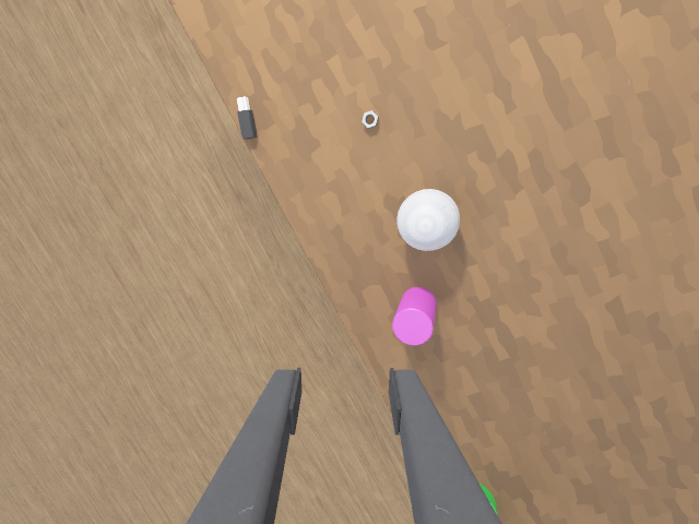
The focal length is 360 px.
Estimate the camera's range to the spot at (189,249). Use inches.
~64.6 inches

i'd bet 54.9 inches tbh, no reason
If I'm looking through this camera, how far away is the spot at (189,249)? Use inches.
~64.6 inches

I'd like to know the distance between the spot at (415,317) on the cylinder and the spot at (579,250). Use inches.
~7.4 inches

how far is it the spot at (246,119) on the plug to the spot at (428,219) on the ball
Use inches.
~10 inches

